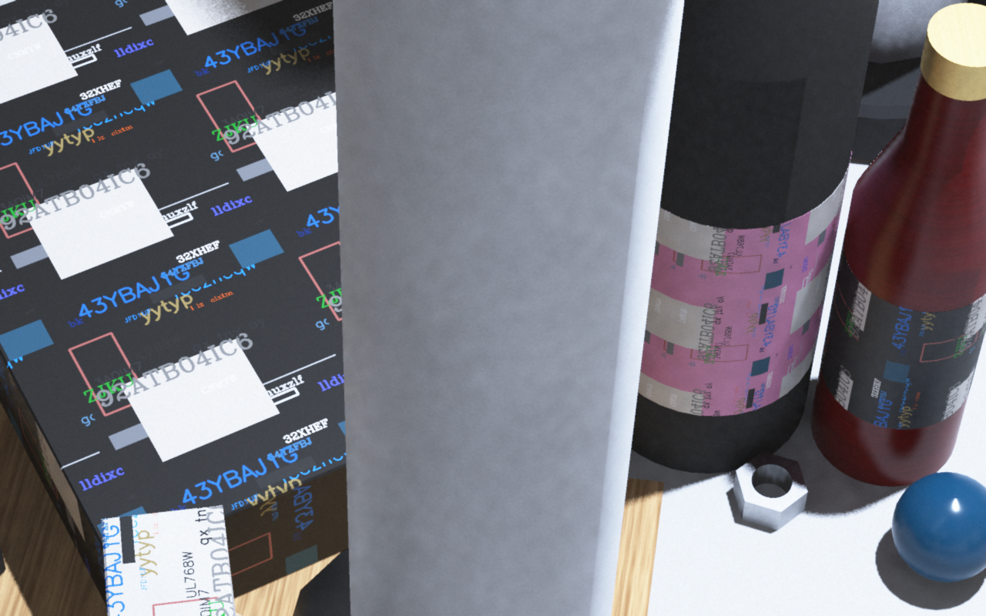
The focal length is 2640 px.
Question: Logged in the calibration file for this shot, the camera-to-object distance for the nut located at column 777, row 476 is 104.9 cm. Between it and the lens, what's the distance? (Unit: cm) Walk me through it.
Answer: Distance ≈ 104.9 cm (from the question)
No estimate is needed, so the answer is 104.9 cm.
